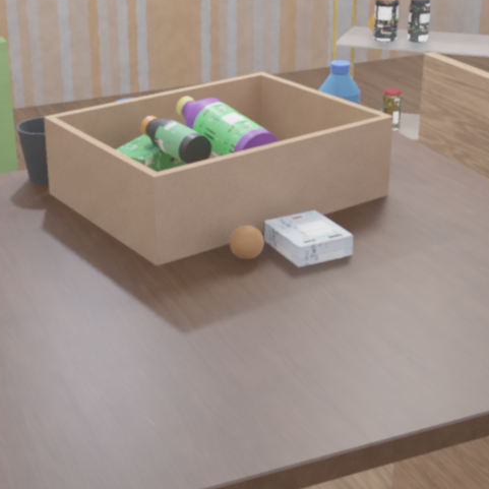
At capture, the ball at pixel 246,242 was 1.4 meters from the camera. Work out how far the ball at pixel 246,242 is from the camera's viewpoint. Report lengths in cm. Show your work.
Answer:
Distance from the camera = 140.0 cm (your figure)
Answer: 140.0 cm
